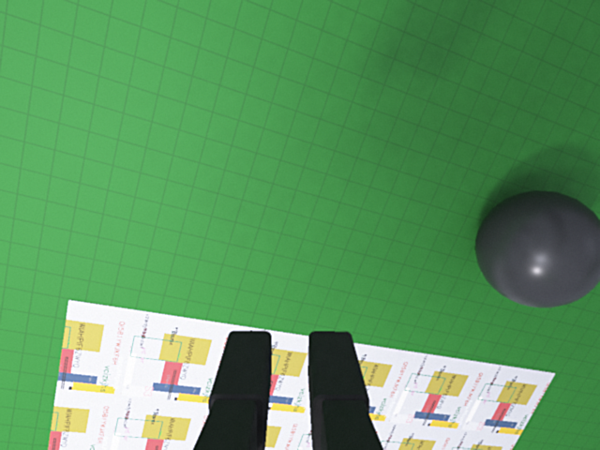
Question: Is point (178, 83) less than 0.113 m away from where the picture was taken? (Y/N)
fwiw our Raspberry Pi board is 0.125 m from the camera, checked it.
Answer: N

